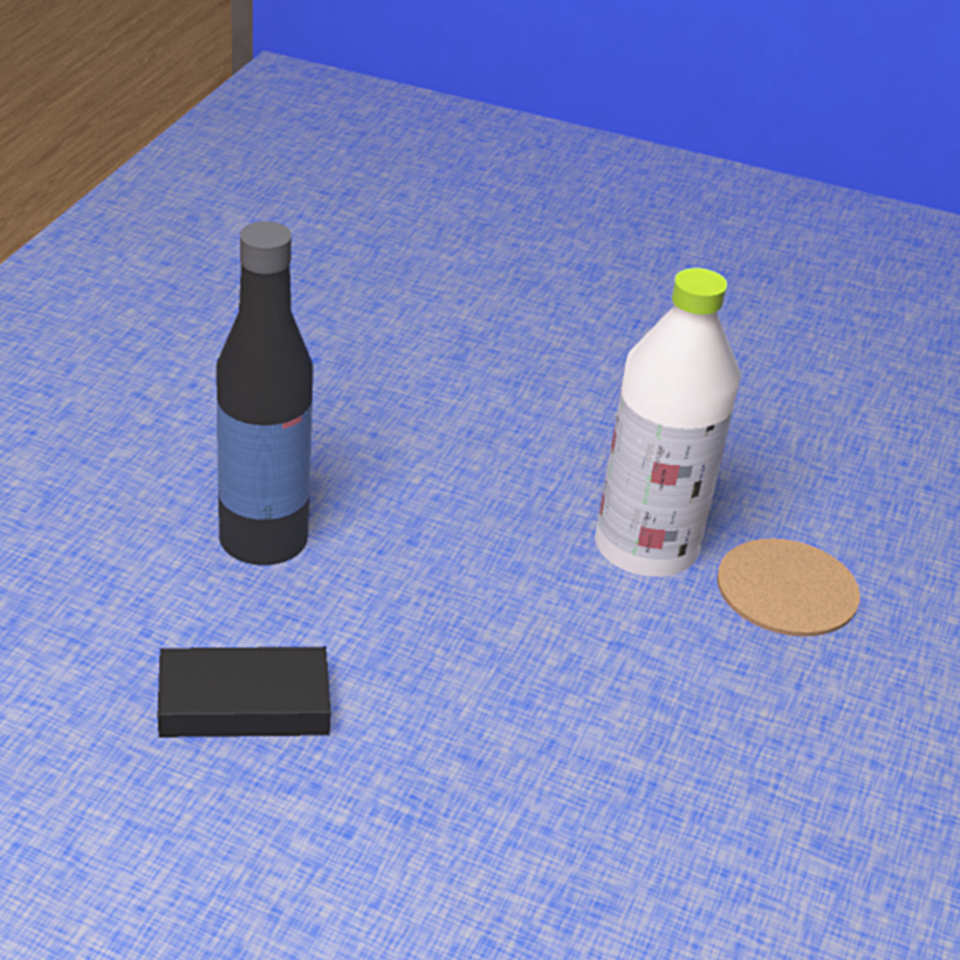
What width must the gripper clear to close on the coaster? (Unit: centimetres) Approximately 8.8 centimeters.
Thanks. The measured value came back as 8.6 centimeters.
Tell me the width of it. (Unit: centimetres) 8.6 centimeters.
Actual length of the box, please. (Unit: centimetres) Approximately 9.7 centimeters.
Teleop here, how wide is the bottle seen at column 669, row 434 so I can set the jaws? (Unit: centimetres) Approximately 6.5 centimeters.
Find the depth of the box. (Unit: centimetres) Approximately 94.9 centimeters.
